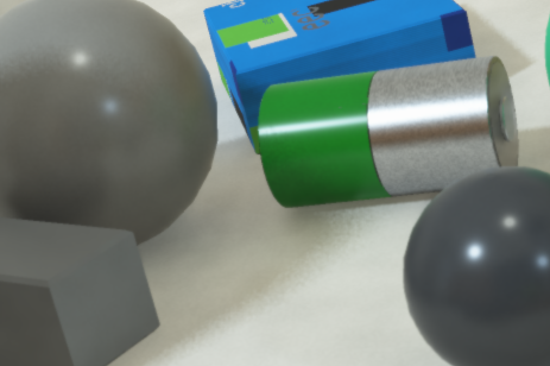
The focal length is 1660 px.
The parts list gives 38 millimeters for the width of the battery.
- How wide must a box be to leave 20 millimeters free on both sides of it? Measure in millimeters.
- 78 millimeters.
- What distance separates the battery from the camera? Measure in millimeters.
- 491 millimeters.
